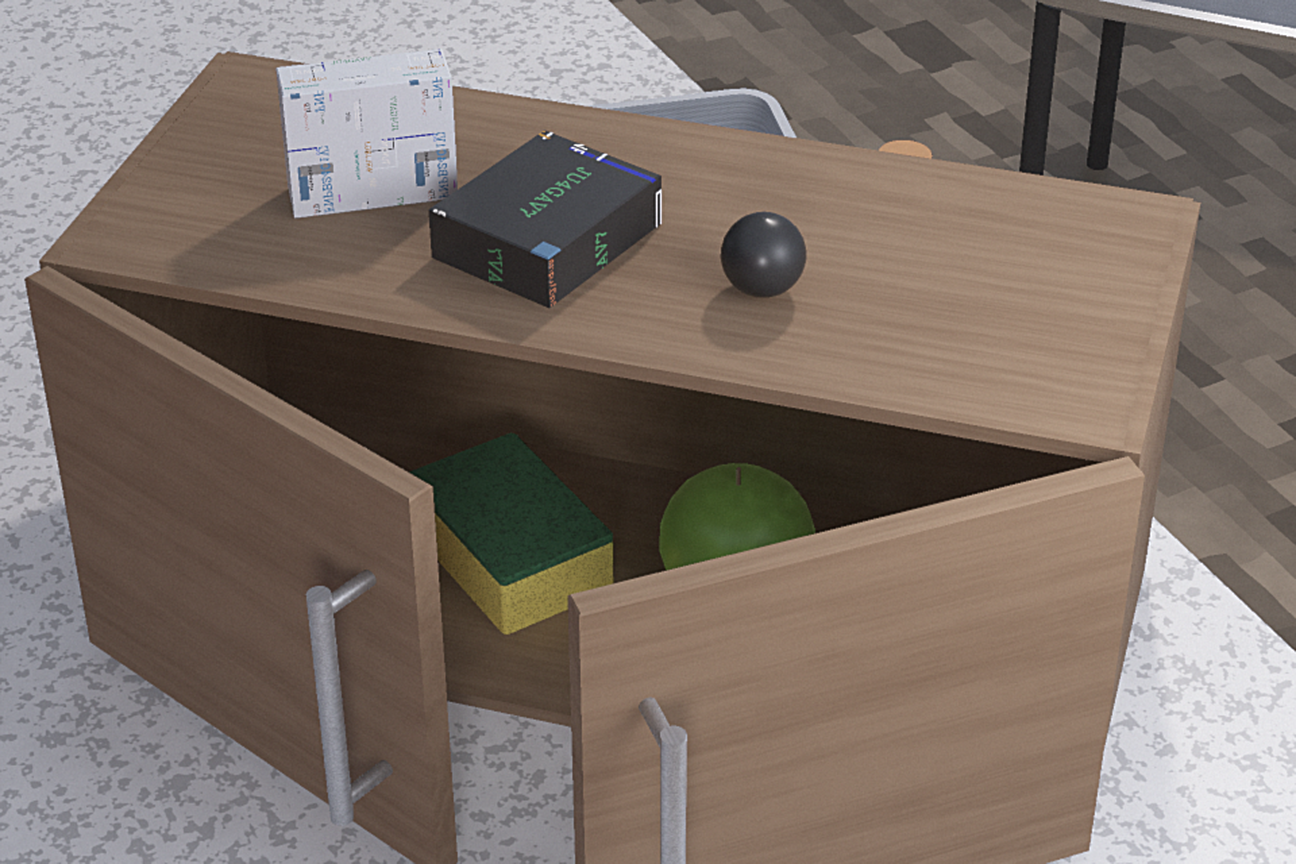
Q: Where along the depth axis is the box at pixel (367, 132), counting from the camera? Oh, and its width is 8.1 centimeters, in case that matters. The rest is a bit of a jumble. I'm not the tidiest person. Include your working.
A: Physical size = 8.1 cm (your figure)
Endpoints: (284, 143), (453, 123)
Apparent size = √((453 − 284)² + (143 − 123)²) = 170 px
Focal length ≈ 2610 px
Depth = focal length × physical size / apparent size = 2610 × 8.1 / 170 = 124.4 cm
